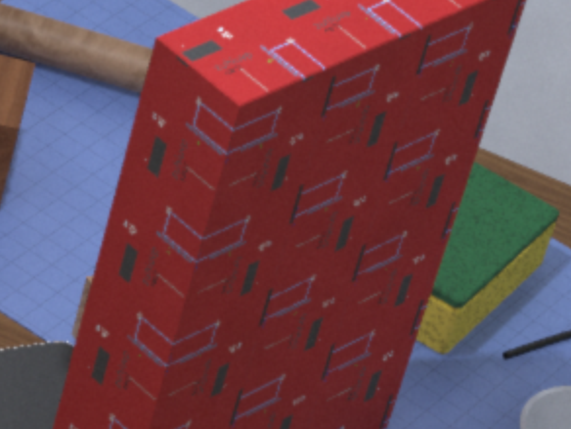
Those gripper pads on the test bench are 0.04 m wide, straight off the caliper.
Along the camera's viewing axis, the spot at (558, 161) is 2.93 m out.
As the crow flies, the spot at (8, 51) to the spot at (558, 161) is 0.57 m.
